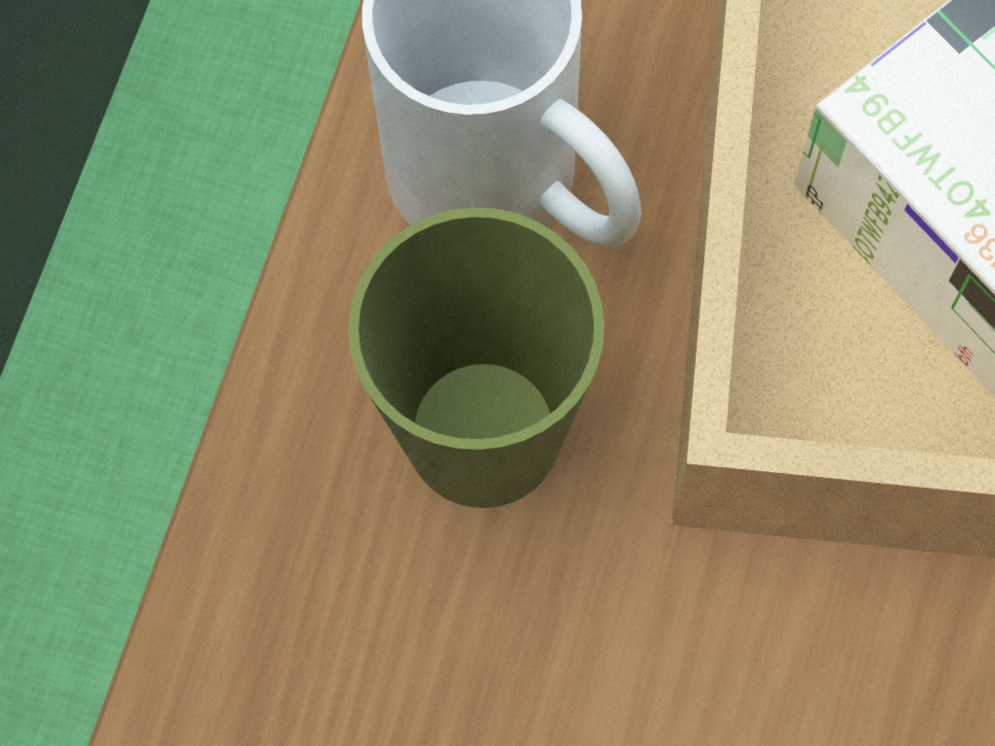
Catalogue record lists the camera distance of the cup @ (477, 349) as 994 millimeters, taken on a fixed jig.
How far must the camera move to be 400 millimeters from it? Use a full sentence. That comes to 594 millimeters.
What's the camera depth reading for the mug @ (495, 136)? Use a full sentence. The distance from the camera to the mug @ (495, 136) is 911 millimeters.
